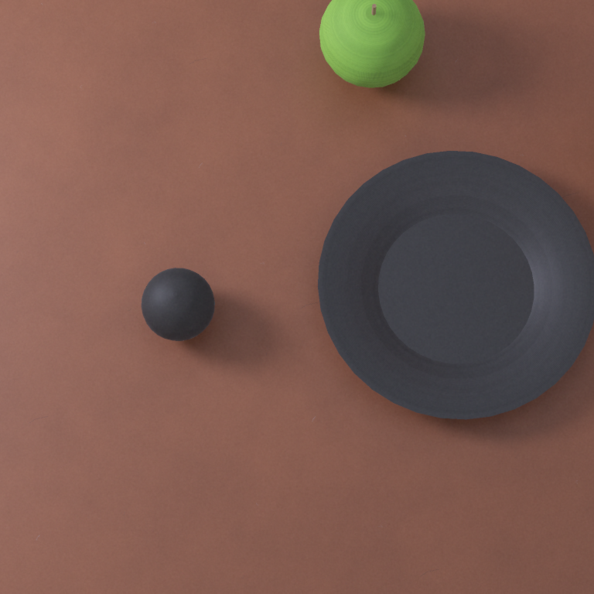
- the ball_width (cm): 4.2
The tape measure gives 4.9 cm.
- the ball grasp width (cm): 4.9
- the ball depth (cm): 112.1
